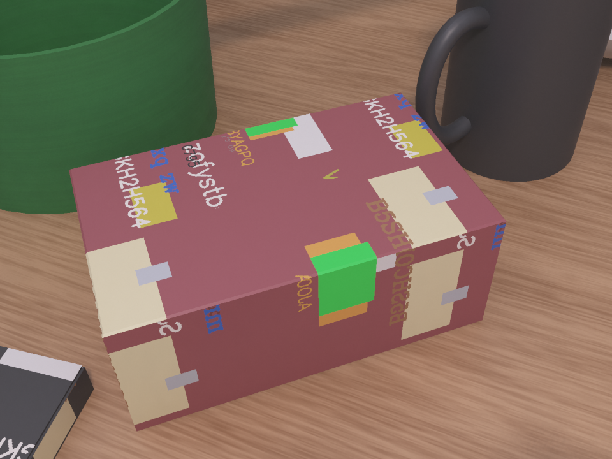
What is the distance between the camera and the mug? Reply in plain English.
Around 0.348 m.

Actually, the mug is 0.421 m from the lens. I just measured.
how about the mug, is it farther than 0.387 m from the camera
Yes

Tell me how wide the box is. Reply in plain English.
0.189 m wide.

